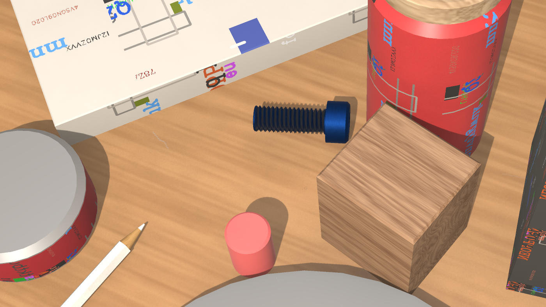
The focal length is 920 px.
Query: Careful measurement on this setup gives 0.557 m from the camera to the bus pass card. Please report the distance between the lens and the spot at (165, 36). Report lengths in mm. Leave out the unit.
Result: 566
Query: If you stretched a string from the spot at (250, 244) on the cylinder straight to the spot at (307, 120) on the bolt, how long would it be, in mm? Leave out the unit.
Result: 92
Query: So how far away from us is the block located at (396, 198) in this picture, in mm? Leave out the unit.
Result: 443
